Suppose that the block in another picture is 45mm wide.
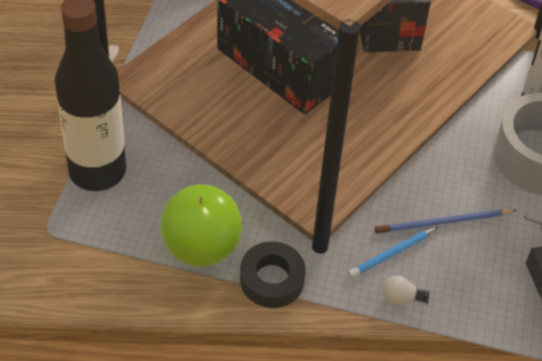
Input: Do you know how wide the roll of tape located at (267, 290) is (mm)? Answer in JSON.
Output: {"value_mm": 61}
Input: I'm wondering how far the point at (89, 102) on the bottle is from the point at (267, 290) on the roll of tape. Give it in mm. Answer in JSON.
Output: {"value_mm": 240}
